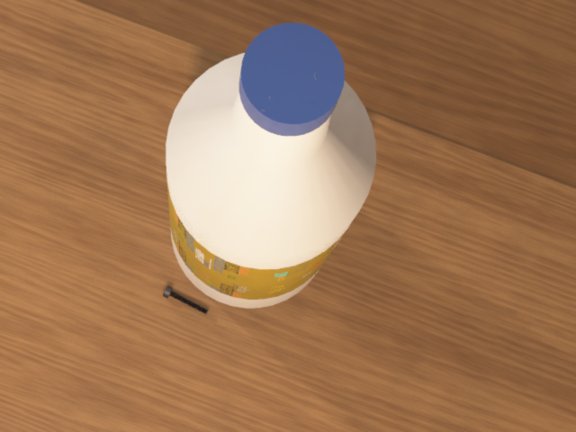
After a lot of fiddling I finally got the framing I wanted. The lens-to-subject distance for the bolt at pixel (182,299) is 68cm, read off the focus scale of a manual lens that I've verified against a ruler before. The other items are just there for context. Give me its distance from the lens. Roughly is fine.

68cm

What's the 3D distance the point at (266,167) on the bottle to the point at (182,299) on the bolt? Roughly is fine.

about 22cm

